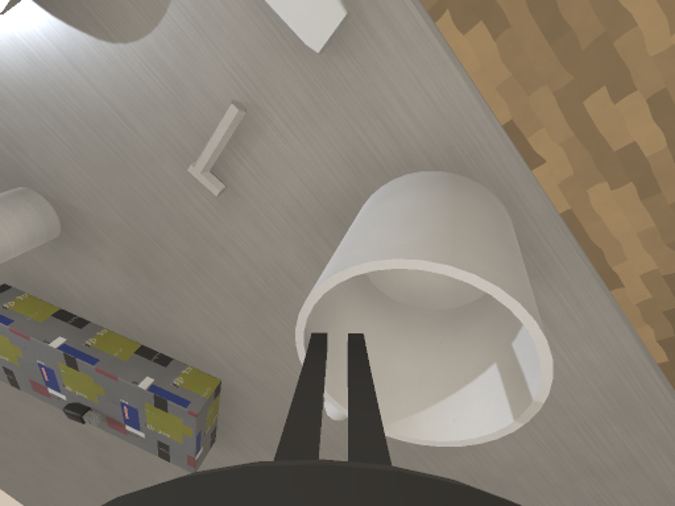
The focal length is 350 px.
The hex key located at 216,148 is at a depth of 17.5 cm.
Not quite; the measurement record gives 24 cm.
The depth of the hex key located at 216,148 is 24 cm.
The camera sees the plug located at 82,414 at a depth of 40.8 cm.
